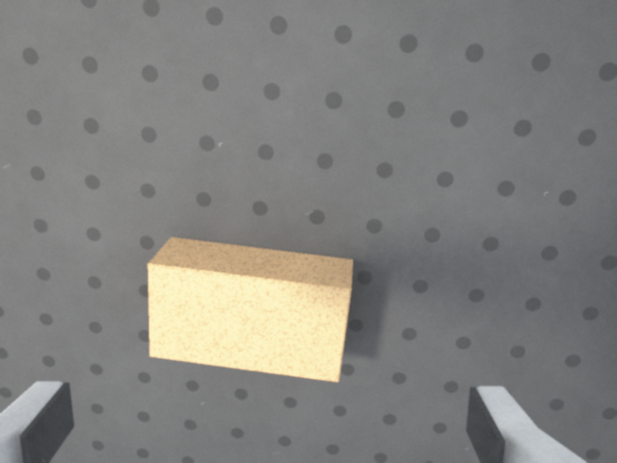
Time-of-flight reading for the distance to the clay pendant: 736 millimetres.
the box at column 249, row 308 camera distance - 254 millimetres.
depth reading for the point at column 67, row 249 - 290 millimetres.
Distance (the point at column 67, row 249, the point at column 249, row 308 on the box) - 109 millimetres.
